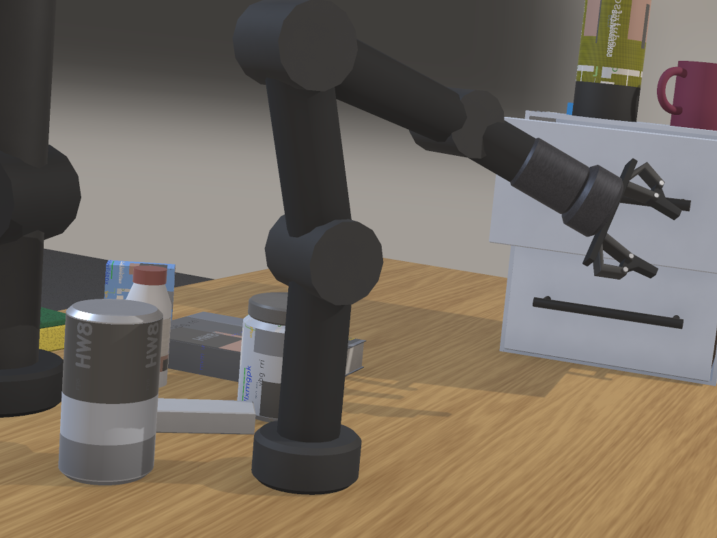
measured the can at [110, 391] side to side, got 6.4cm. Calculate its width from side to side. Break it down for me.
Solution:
True size ≈ 6.4 cm (given)
Answer: 6.4 cm
